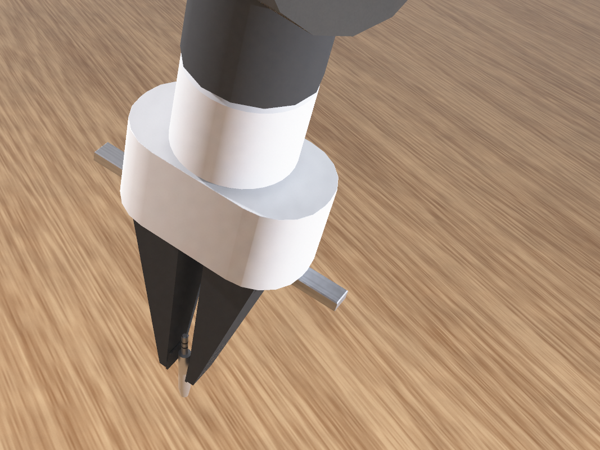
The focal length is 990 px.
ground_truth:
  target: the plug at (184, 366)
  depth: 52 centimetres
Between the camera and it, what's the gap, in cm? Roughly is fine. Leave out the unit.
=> 52
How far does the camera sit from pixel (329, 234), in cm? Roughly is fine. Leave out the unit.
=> 115
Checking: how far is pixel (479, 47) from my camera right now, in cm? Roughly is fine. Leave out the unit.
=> 215
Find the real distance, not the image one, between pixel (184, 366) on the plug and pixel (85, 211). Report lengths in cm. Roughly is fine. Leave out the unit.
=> 58
